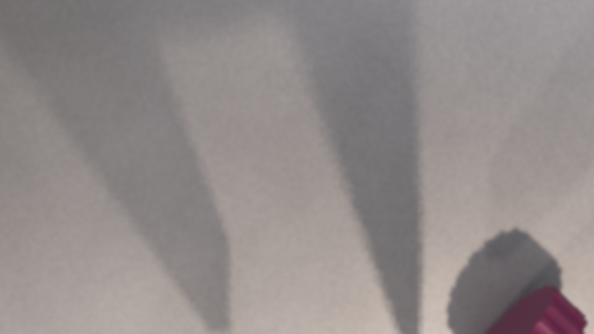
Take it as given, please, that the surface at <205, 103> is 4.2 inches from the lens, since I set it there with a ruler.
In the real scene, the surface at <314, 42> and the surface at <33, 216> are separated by 1.6 inches, point to point.
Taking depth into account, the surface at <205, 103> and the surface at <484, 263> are 1.5 inches apart.
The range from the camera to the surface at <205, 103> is 4.2 inches.
